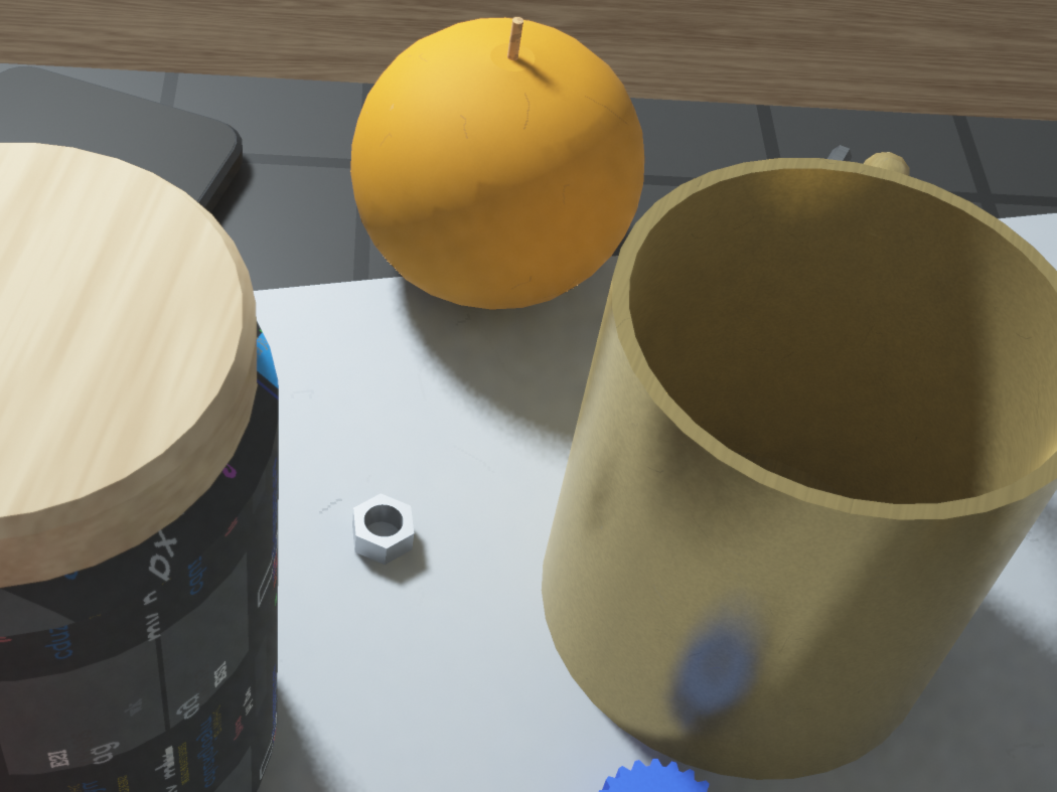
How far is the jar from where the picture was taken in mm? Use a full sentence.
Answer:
Along the camera's viewing axis, the jar is 202 millimeters out.
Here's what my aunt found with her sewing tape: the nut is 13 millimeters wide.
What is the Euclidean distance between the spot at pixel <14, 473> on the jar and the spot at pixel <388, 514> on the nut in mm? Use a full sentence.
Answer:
Taking depth into account, the spot at pixel <14, 473> on the jar and the spot at pixel <388, 514> on the nut are 152 millimeters apart.
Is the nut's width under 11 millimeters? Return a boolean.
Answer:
False
